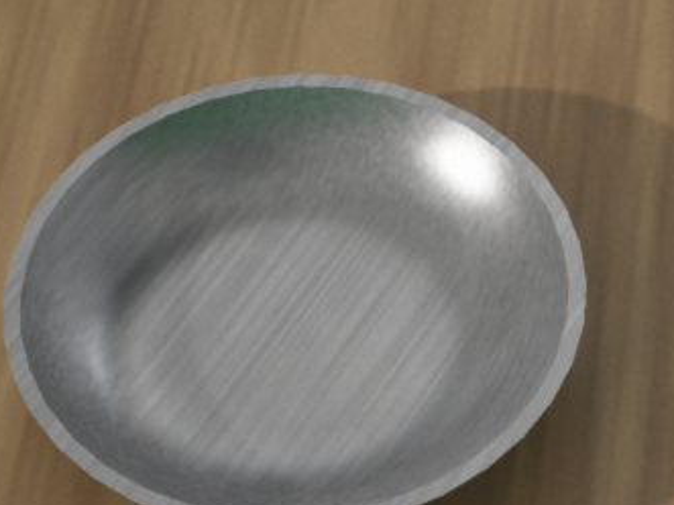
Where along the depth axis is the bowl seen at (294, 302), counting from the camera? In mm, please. About 555 millimetres from the camera.
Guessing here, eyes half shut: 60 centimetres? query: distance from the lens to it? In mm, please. Close to 555 millimetres.
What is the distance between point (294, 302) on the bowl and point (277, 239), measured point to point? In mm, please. 15 millimetres or so.
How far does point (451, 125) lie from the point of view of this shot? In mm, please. Roughly 562 millimetres from the viewpoint.
